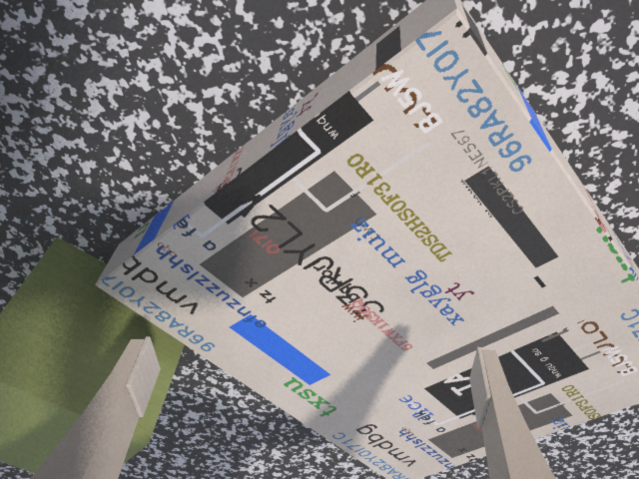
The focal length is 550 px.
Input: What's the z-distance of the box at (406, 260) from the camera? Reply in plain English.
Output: It's 16.6 cm away.
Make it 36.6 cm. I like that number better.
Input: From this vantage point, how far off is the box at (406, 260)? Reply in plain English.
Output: Roughly 16.6 cm from the viewpoint.
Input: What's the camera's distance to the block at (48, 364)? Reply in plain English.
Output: Estimated at 17.5 cm.
